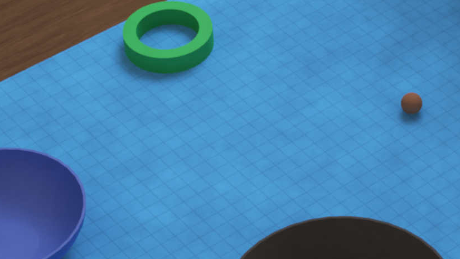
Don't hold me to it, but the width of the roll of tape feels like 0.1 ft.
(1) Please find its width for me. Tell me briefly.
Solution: 0.3 ft wide.
